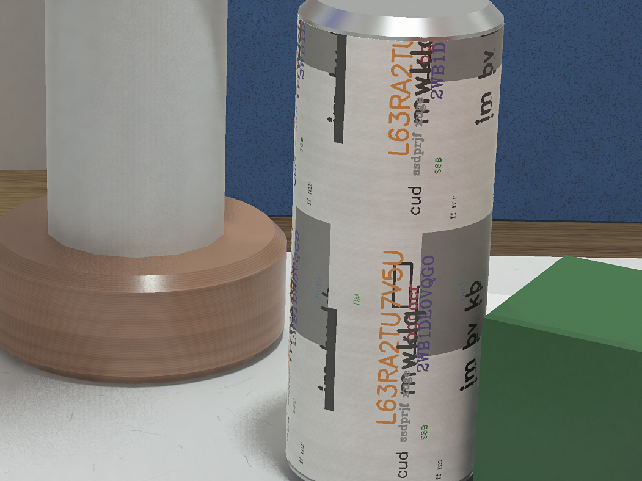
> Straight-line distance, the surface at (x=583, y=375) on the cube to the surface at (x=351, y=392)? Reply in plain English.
The vector from the surface at (x=583, y=375) on the cube to the surface at (x=351, y=392) has a length of 6.1 centimetres.
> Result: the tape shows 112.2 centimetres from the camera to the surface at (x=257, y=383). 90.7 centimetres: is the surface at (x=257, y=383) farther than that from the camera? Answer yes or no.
Yes.
